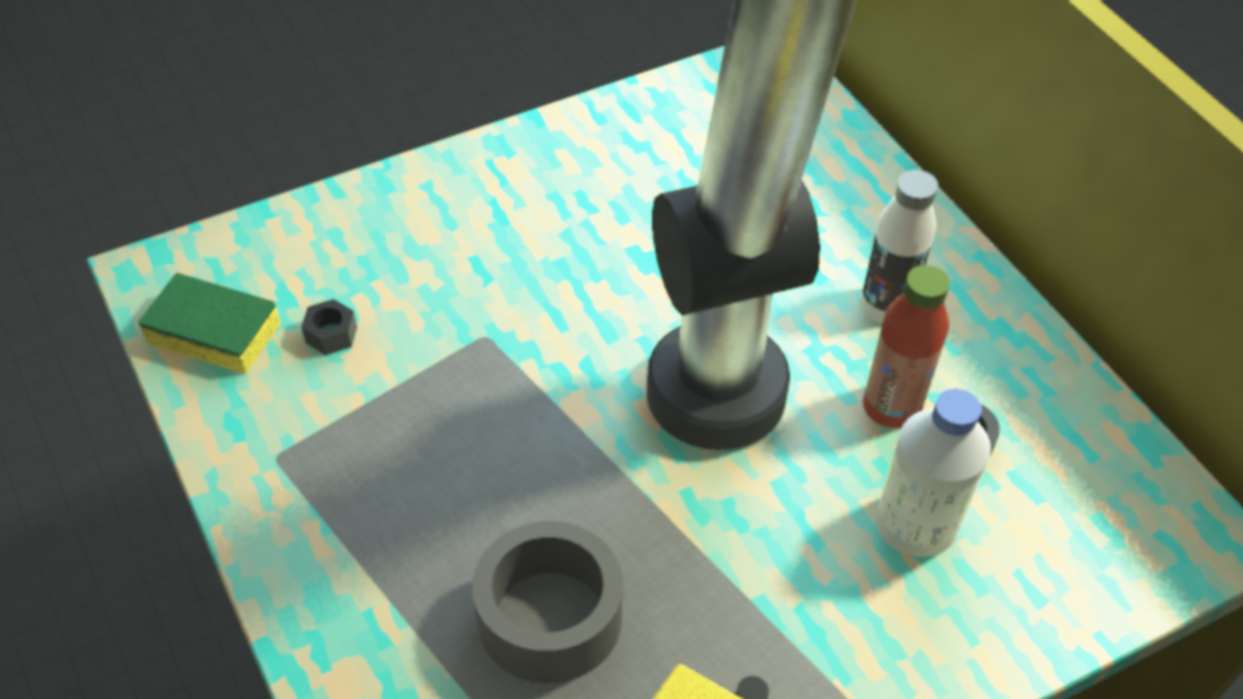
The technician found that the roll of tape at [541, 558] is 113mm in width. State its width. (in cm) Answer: 11.3
